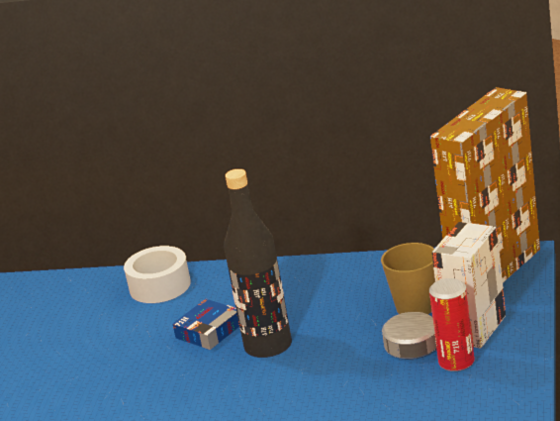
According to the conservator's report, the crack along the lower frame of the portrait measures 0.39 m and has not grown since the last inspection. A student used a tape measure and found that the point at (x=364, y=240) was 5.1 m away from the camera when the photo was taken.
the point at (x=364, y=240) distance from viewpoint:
5.1 m
